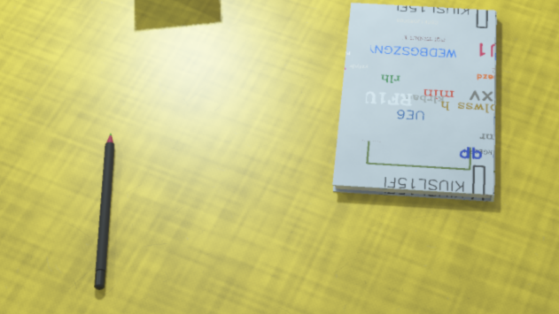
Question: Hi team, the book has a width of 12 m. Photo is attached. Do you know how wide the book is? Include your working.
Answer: 12 m can't be right, so I'll go by the picture.
Depth: about 99.4 cm
Opposite edges: (342, 97), (494, 106)
Apparent span = sqrt((494 - 342)^2 + (106 - 97)^2) = 152 px
Focal length: about 1310 px
Actual span = depth * apparent span / focal length = 99.4 * 152 / 1310 = 11.5 cm
